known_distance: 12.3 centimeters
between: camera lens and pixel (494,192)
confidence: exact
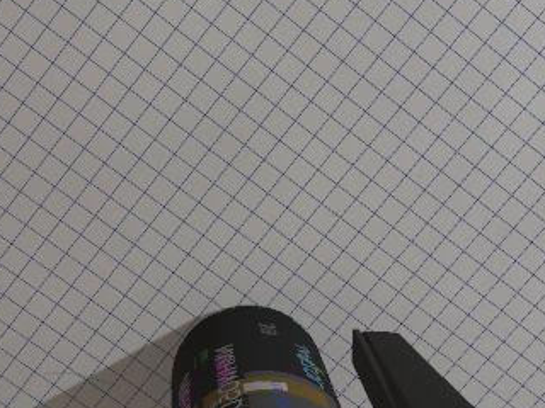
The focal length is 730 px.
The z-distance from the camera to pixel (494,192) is 12.3 centimeters.
